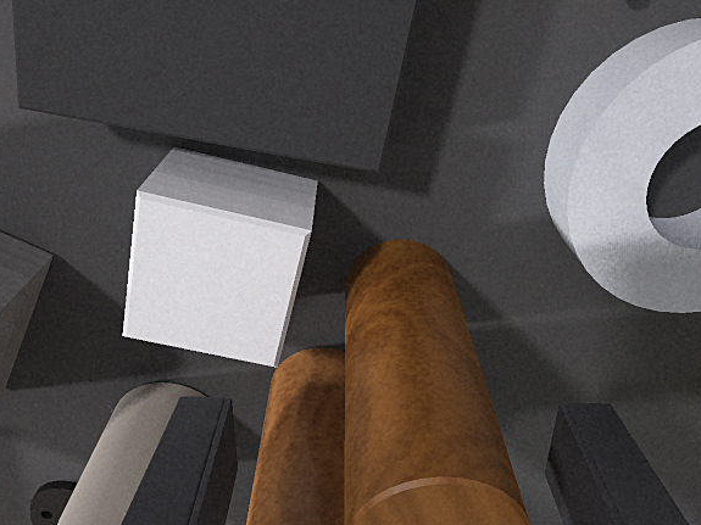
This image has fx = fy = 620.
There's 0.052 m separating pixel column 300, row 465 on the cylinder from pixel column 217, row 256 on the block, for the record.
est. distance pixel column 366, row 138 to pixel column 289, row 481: 0.078 m
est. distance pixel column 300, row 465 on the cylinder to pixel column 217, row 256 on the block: 0.052 m
